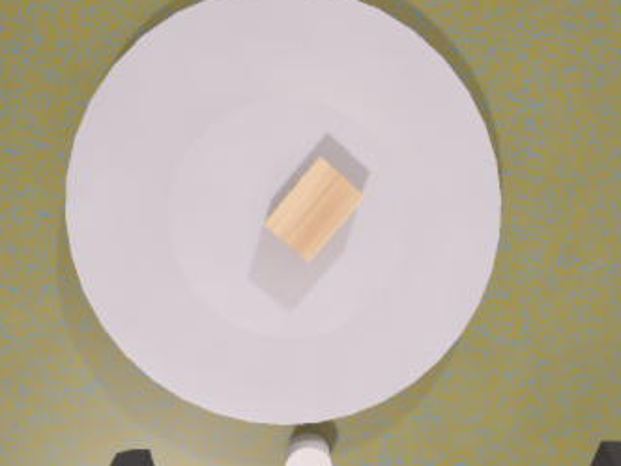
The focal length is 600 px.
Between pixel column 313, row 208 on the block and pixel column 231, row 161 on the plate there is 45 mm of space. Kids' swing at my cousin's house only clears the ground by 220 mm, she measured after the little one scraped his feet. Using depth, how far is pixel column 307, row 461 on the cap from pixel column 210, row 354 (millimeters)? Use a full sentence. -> The 3D distance between pixel column 307, row 461 on the cap and pixel column 210, row 354 comes to 75 mm.
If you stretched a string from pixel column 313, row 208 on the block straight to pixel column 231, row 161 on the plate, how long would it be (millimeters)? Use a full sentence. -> A straight line from pixel column 313, row 208 on the block to pixel column 231, row 161 on the plate would be 45 mm long.
